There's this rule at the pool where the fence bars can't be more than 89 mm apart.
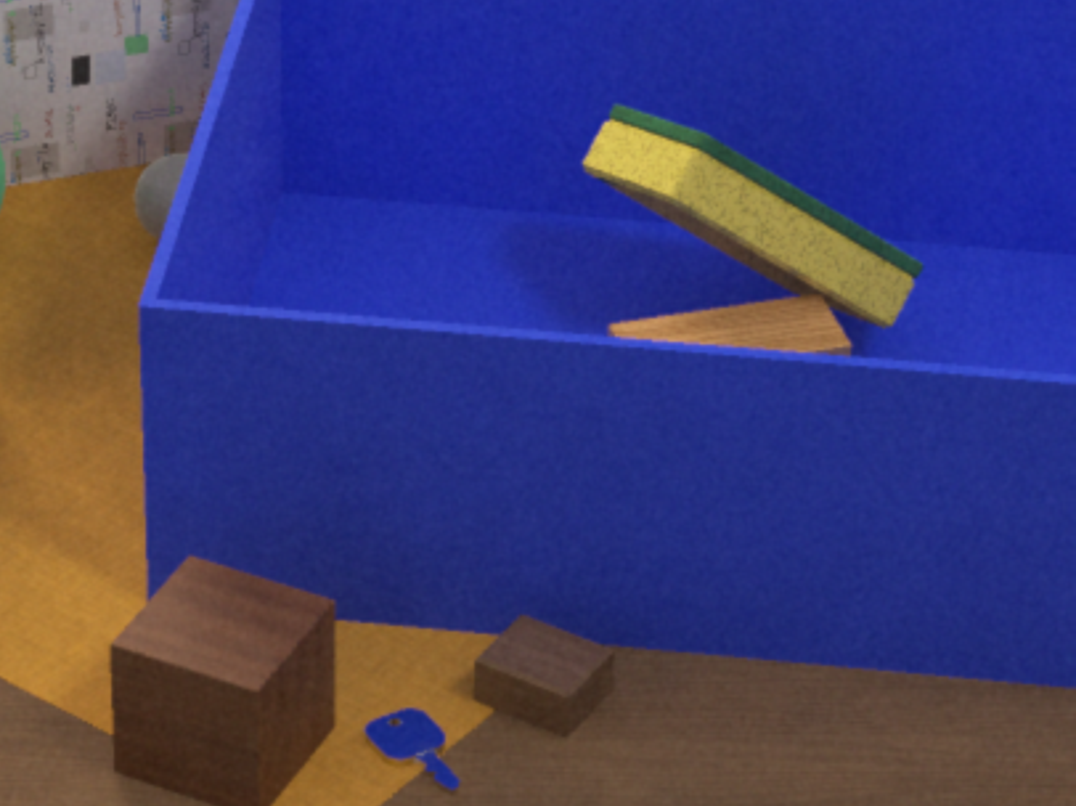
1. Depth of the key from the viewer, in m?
1.51
